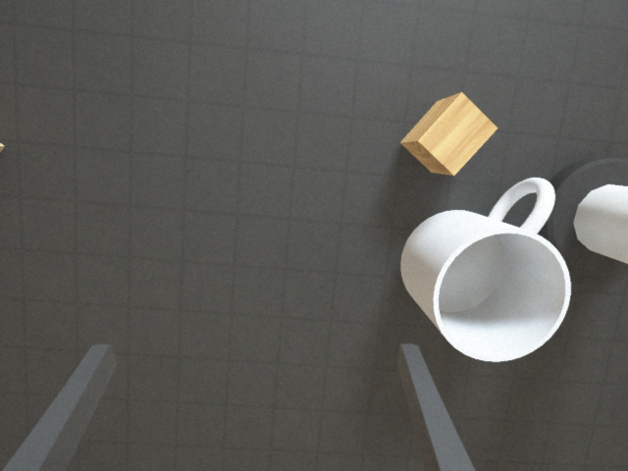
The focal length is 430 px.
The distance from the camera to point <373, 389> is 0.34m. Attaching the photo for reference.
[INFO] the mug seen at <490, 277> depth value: 0.323m
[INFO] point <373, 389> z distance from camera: 0.34m
